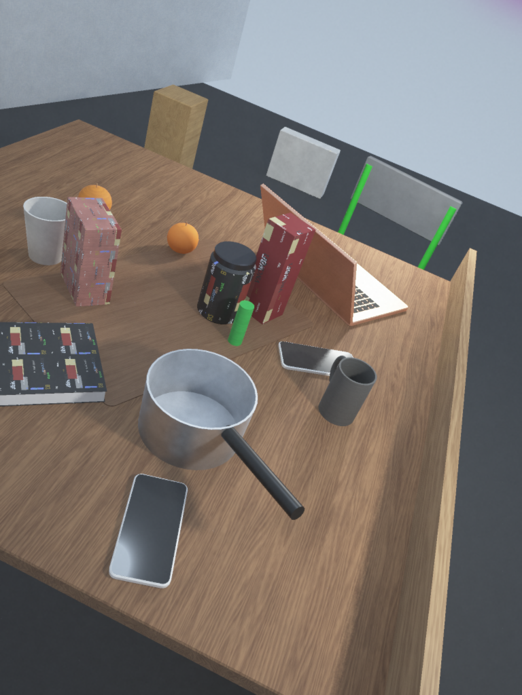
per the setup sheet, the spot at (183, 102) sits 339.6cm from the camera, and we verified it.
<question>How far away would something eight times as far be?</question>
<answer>Going by the figure you gave, it's 2716.8cm.</answer>
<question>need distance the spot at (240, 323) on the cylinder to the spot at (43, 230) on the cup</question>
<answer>It comes to 47.3cm.</answer>
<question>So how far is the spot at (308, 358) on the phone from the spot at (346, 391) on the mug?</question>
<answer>I get 20.7cm.</answer>
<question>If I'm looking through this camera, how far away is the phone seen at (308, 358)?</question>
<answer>It's 135.5cm away.</answer>
